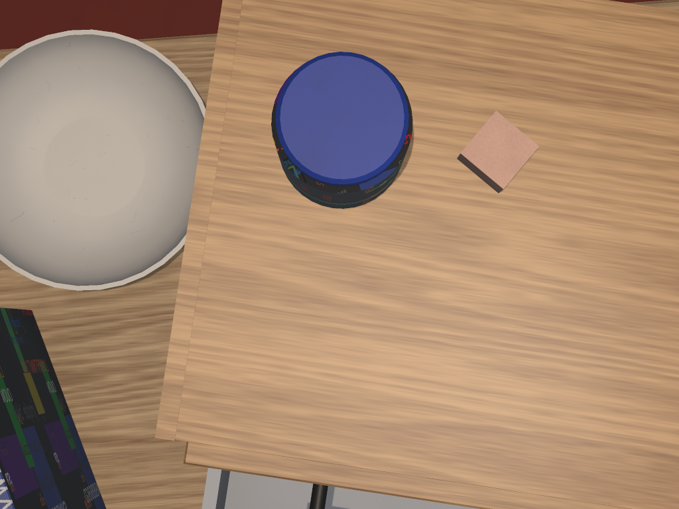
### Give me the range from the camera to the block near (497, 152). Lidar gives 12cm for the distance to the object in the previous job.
The depth is 86.1cm.

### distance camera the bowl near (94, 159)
Roughly 119.6cm from the viewpoint.

